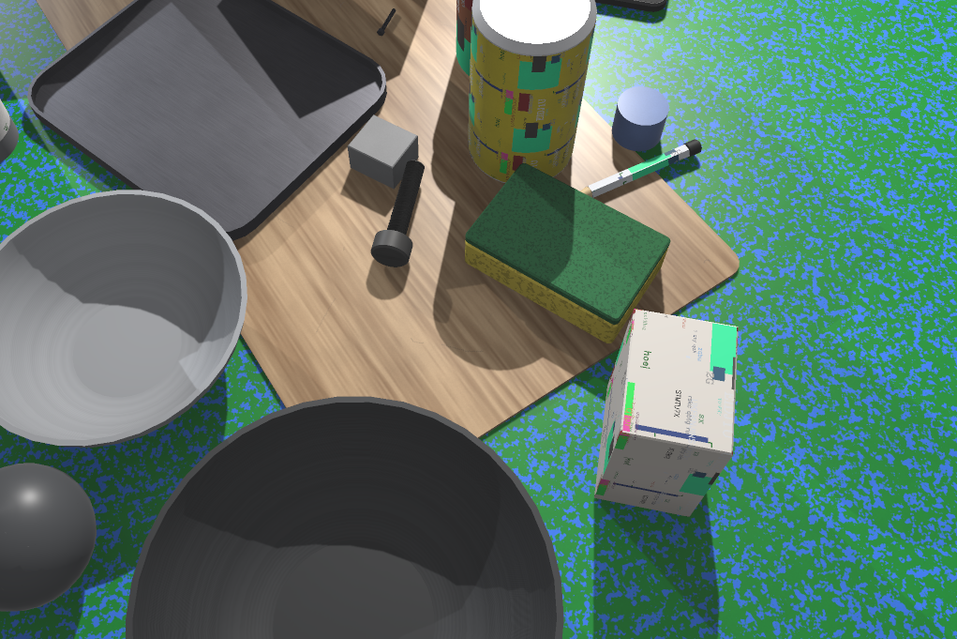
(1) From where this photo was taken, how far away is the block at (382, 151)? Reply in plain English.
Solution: Relative to the camera, the block at (382, 151) sits at a depth of 58.3 centimetres.
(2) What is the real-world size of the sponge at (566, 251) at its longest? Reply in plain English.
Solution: The overall length of the sponge at (566, 251) works out to 9.9 centimetres.
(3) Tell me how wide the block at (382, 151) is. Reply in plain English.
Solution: The width of the block at (382, 151) is 3.6 centimetres.
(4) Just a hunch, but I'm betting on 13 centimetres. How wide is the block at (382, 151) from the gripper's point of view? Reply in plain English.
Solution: The width across the block at (382, 151) works out to 3.6 centimetres.
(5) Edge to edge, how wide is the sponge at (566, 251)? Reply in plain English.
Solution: For the sponge at (566, 251), the width is 6.9 centimetres.
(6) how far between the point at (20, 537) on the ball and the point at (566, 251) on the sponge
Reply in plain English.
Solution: The direct distance between the point at (20, 537) on the ball and the point at (566, 251) on the sponge works out to 30.6 centimetres.
